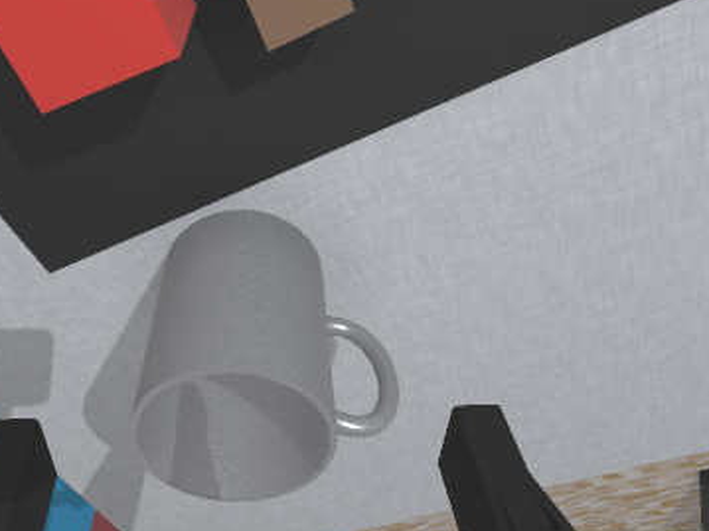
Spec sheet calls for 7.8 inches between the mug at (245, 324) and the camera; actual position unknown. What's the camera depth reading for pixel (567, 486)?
61.8 inches

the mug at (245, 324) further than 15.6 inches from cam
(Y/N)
N

